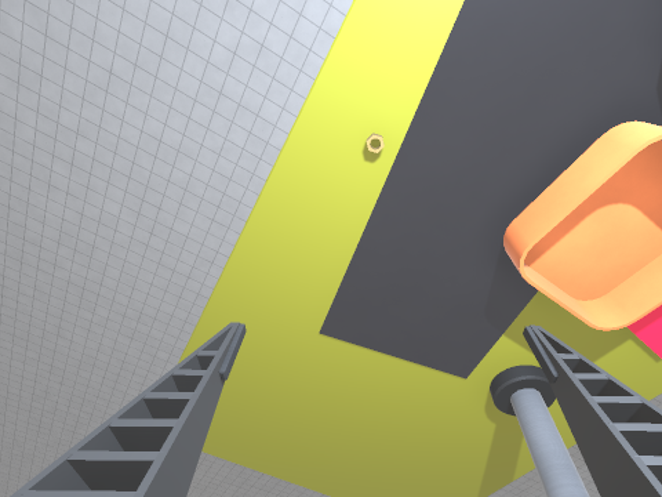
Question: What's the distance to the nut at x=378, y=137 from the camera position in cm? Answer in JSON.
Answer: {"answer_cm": 33}

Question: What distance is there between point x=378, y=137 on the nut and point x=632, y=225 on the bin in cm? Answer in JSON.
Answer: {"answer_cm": 29}

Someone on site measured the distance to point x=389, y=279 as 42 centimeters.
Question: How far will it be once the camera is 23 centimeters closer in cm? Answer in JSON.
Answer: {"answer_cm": 19}

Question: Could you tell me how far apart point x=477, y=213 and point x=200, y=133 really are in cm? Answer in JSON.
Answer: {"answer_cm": 101}

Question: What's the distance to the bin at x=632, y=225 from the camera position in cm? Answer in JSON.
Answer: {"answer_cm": 34}

